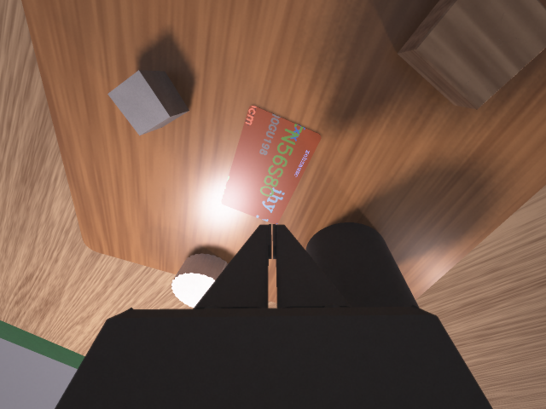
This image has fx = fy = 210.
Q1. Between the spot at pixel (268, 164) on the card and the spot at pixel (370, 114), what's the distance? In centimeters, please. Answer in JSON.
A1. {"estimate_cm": 7.7}

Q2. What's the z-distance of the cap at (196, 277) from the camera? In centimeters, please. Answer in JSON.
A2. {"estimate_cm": 20.3}

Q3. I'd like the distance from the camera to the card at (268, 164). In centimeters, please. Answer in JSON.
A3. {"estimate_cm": 16.3}

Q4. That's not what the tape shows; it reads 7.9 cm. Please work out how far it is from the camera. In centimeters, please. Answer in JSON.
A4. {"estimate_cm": 7.9}

